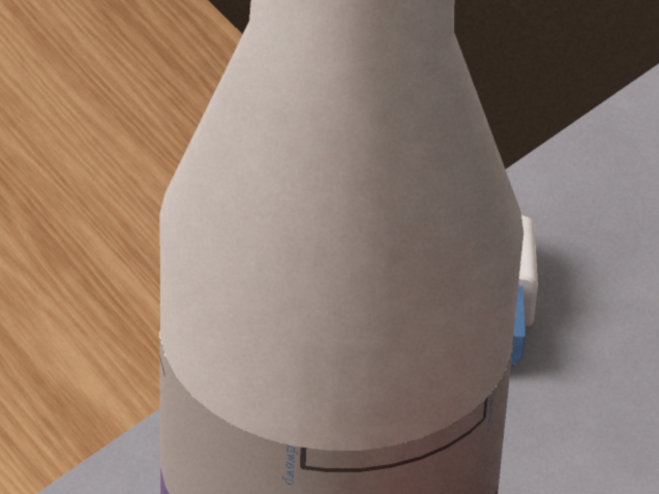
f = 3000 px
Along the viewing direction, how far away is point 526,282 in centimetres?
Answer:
approx. 67cm
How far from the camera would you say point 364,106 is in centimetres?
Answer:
approx. 45.6cm
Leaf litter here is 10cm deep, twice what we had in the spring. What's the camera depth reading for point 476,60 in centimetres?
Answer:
approx. 182.6cm
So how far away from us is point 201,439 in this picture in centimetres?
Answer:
approx. 49.8cm
